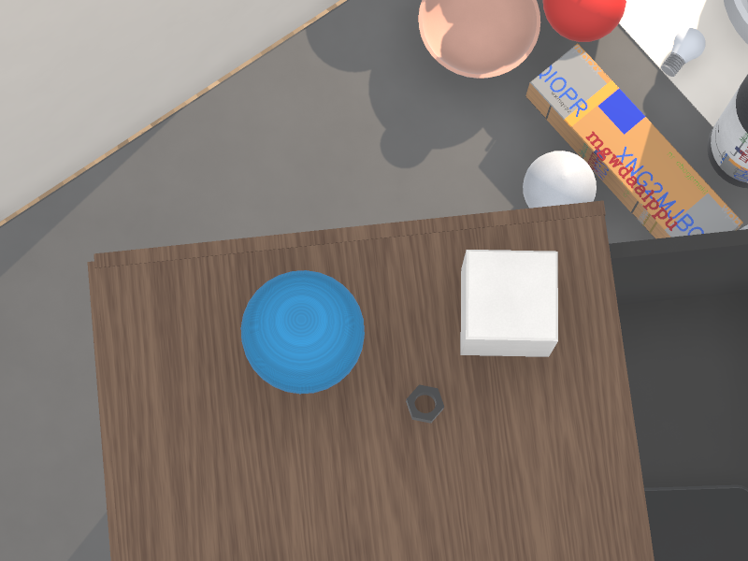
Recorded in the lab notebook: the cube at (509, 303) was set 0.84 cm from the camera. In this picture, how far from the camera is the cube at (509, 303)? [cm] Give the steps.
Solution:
0.84 cm can't be right, so I'll go by the picture.
True size ~ 4.5 cm
Opposite edges: (461, 303), (557, 303)
Apparent size = 557 - 461 = 96 px
Focal length ~ 1810 px
Distance = focal length * true size / apparent size = 1810 * 4.5 / 96 = 84.8 cm
